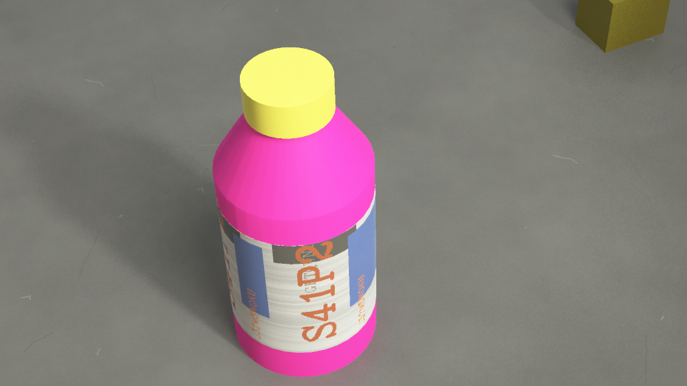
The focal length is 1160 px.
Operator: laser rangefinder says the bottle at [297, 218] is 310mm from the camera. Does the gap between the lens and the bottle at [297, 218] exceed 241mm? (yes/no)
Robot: yes
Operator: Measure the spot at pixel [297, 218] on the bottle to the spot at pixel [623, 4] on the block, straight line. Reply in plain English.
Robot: Between the spot at pixel [297, 218] on the bottle and the spot at pixel [623, 4] on the block, the distance is 206mm.
